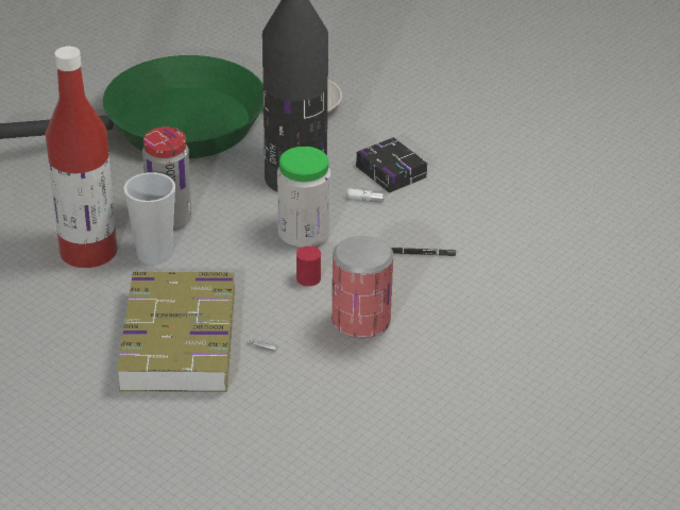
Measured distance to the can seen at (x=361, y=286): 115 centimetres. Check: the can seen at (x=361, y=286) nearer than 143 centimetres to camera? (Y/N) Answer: Y
